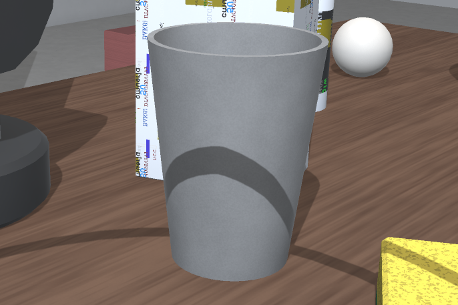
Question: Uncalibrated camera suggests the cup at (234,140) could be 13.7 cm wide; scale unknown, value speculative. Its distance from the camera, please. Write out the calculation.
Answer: Physical size ~ 6.8 cm
Endpoints: (160, 151), (307, 151)
Apparent size = 307 - 160 = 147 px
Focal length ~ 800 px
Depth = focal length * physical size / apparent size = 800 * 6.8 / 147 = 37.0 cm
